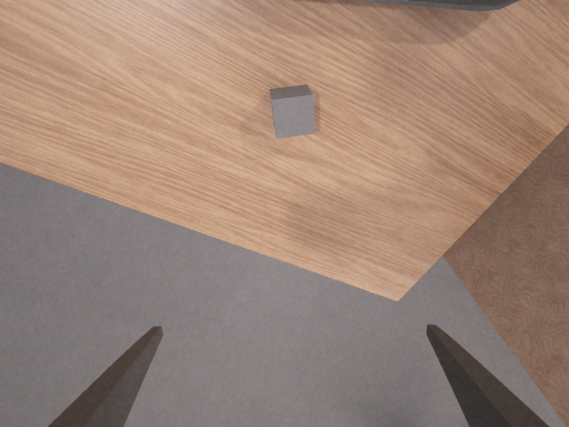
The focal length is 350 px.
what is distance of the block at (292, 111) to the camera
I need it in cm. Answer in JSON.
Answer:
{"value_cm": 29.2}
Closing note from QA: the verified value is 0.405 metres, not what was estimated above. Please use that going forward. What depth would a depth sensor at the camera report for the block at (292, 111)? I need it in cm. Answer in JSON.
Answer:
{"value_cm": 40.5}
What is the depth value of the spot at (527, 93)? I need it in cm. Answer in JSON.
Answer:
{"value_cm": 47.1}
